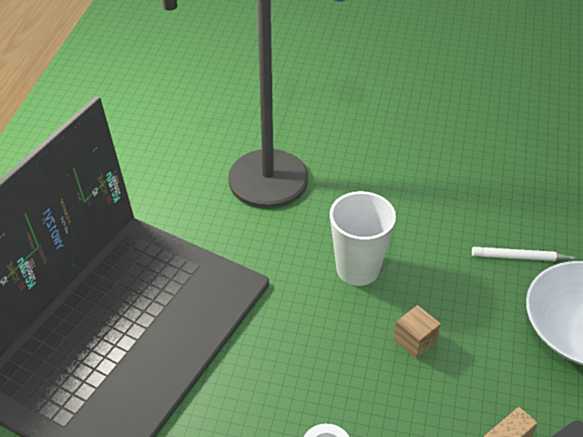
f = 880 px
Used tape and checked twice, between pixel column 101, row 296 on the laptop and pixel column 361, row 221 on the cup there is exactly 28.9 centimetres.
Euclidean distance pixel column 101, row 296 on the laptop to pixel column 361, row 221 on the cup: 28.9 centimetres.
